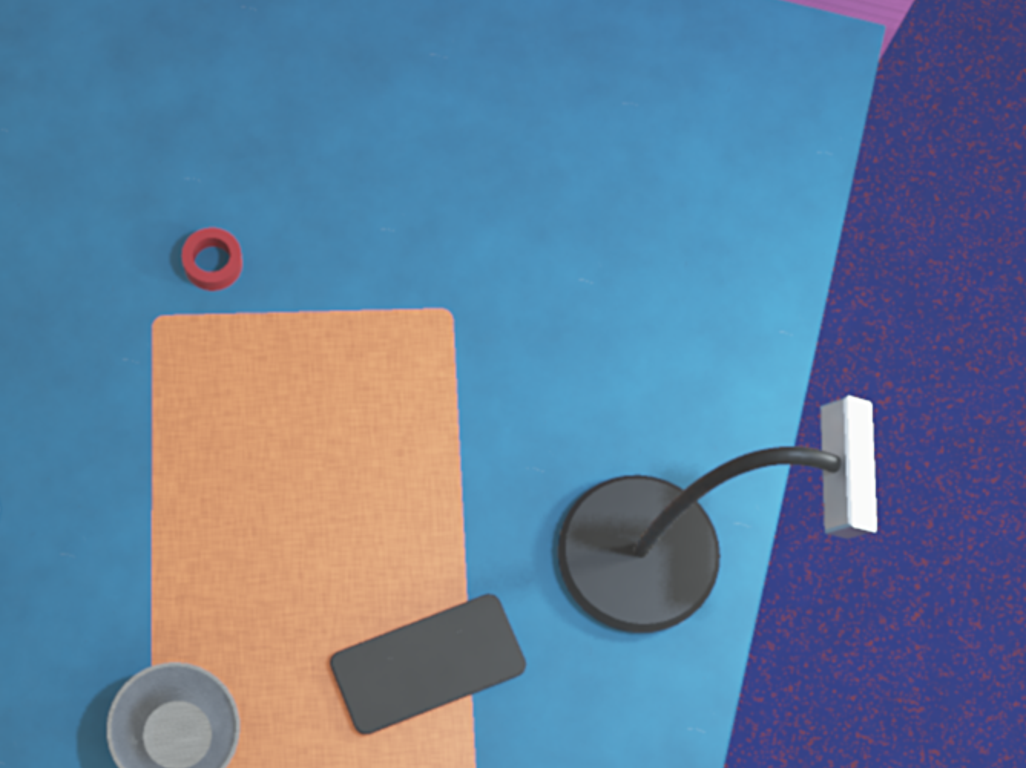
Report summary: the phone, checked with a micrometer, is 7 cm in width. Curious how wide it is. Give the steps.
True size ≈ 7.0 cm, as given
So the width is 7.0 cm.
